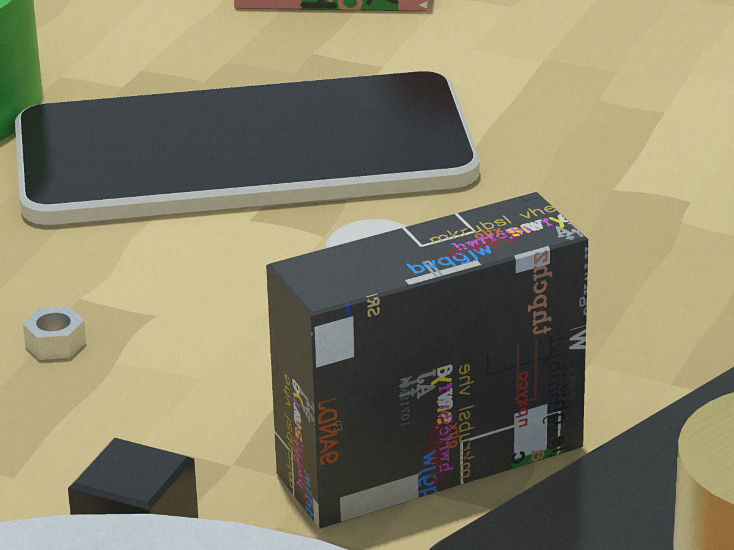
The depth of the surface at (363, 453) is 71.2 cm.
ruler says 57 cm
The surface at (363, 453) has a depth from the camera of 57 cm.
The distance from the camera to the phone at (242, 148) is 70.8 cm.
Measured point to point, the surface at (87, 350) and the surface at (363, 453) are 9.8 cm apart.
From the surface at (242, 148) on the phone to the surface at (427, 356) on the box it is 15.9 cm.
